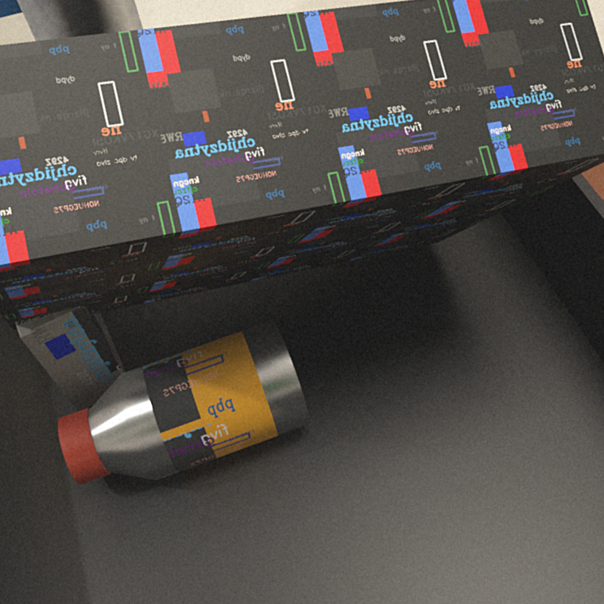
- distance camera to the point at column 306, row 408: 0.324 meters
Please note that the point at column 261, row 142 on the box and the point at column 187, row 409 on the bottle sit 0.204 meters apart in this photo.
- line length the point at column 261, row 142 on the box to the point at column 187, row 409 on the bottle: 0.204 meters
